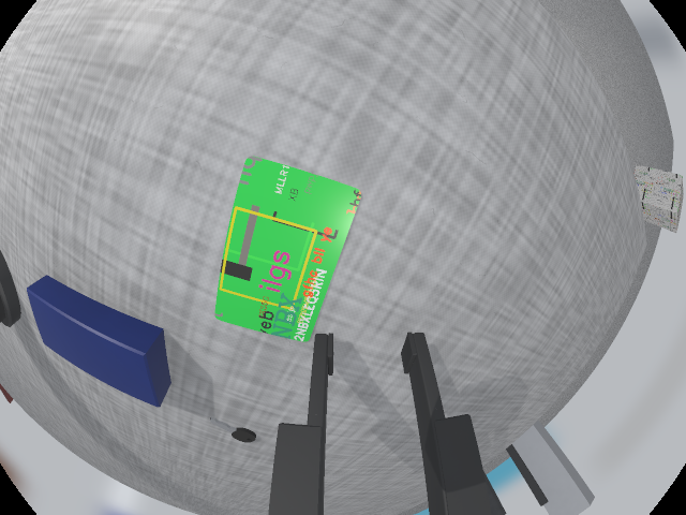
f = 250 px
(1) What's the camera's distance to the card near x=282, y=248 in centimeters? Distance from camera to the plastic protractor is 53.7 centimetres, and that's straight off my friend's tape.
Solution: 11.2 centimetres
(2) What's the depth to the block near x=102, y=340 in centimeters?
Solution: 8.7 centimetres
